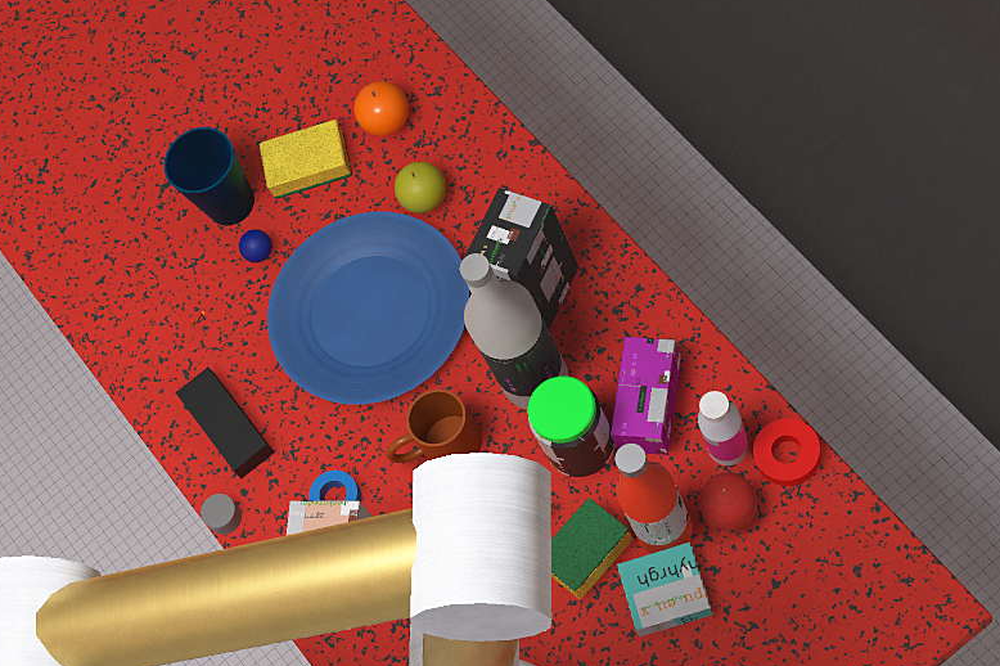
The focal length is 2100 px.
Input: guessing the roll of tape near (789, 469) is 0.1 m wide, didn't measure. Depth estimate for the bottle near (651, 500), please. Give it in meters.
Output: roughly 2.11 m
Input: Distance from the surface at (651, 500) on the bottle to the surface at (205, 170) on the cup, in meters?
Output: roughly 0.74 m
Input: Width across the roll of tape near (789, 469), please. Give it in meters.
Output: roughly 0.07 m
